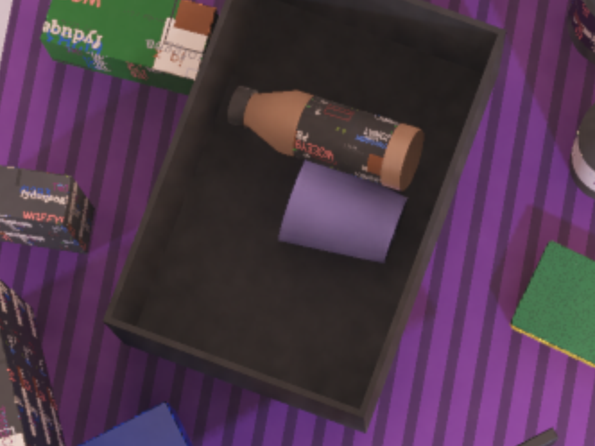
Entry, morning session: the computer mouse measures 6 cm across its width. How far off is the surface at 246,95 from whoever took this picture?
226 cm
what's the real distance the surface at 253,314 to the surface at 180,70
20 cm
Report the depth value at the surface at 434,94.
233 cm
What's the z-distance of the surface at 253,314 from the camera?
231 cm
